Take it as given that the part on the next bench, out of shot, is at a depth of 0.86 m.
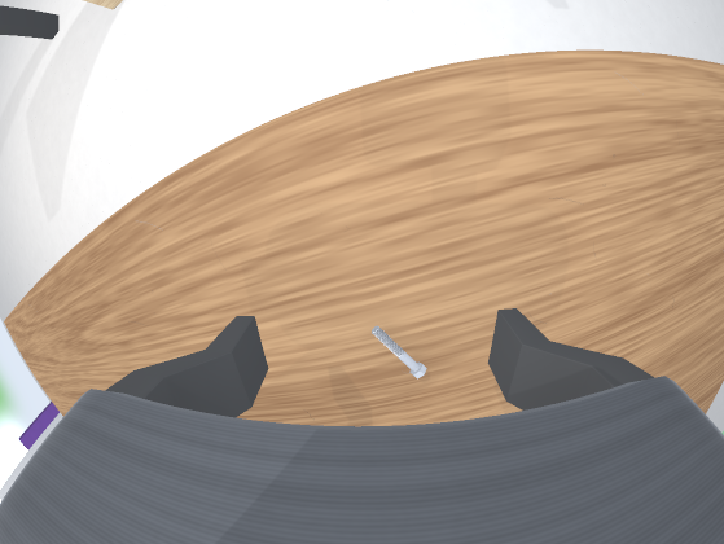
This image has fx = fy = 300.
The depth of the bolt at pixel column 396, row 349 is 0.12 m.
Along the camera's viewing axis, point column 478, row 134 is 0.09 m out.
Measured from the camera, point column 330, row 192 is 0.1 m away.
